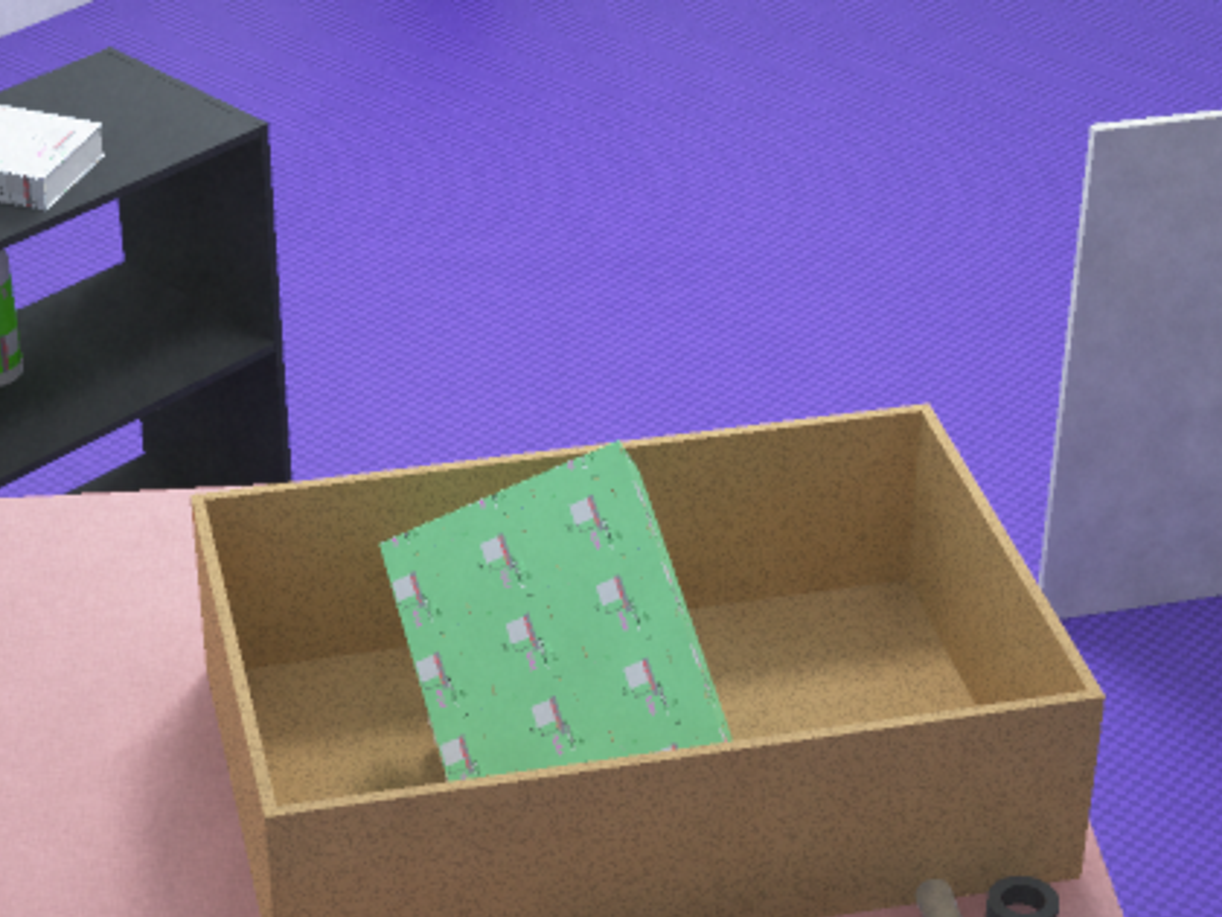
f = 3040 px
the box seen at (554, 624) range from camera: 224 cm
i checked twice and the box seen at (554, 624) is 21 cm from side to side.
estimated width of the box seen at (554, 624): 21 cm
